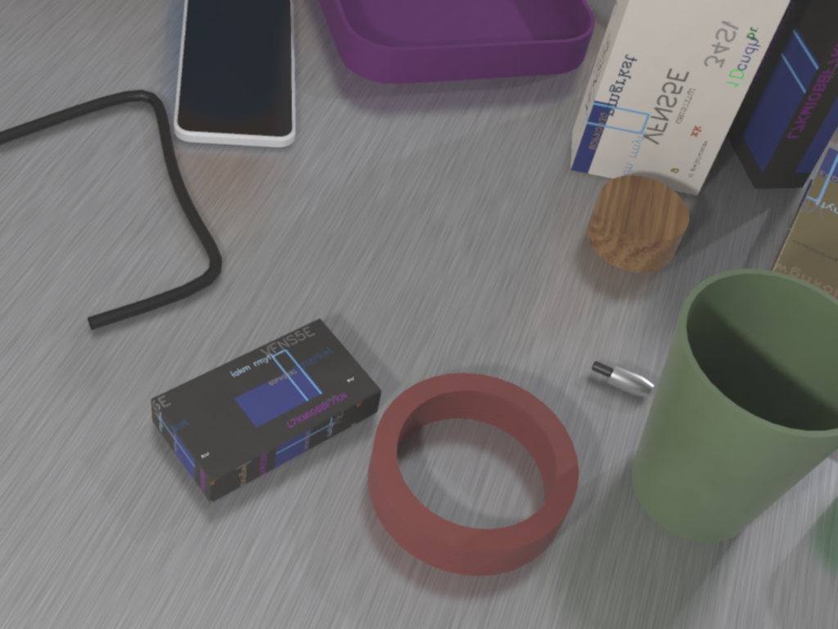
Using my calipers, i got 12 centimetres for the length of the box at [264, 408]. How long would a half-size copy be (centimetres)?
6
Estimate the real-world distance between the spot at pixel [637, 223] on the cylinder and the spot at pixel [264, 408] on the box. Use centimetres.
30.3
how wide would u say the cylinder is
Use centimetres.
6.5
